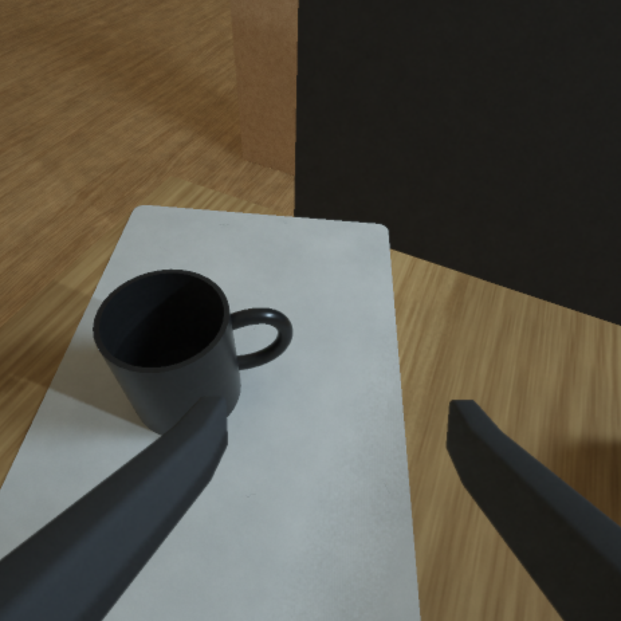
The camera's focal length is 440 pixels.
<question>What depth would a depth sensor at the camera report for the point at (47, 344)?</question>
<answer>32.2 centimeters.</answer>
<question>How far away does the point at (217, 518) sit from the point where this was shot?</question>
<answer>25.3 centimeters.</answer>
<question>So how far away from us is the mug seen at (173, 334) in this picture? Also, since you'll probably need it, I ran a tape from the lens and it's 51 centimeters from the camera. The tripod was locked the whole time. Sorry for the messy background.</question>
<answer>51 centimeters.</answer>
